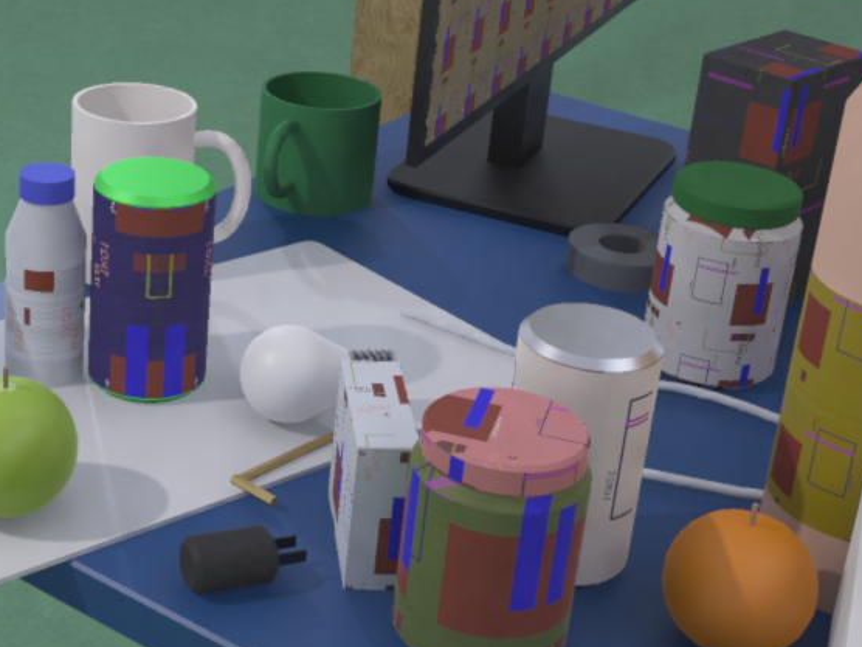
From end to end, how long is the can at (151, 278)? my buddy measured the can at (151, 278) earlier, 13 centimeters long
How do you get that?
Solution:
Physical size ≈ 13.0 cm (from the question)
Answer: 13.0 cm
